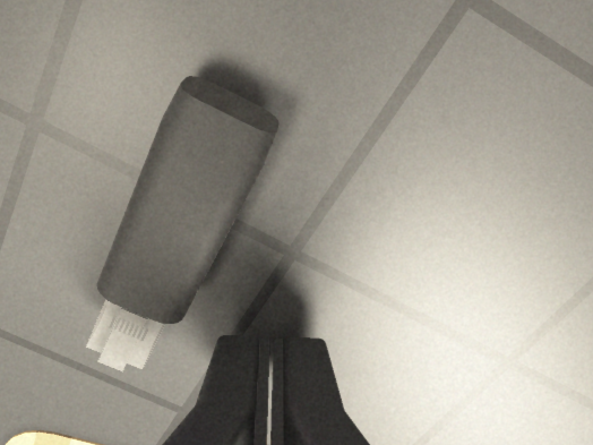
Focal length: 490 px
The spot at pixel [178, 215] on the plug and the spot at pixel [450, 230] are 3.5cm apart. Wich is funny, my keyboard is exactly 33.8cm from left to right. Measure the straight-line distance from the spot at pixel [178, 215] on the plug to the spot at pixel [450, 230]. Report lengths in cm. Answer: 3.5
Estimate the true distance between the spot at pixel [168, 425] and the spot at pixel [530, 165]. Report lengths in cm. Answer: 7
